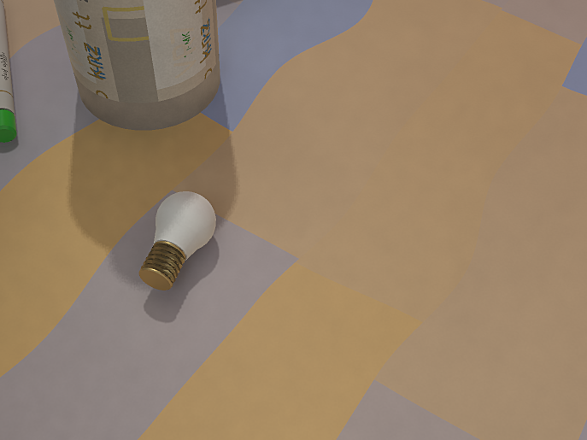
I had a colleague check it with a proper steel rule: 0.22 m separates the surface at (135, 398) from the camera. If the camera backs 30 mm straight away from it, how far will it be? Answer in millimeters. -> 250
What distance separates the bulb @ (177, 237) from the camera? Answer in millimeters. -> 236
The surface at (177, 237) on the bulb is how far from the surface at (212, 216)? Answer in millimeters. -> 15
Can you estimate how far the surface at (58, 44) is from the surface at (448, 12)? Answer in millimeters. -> 180
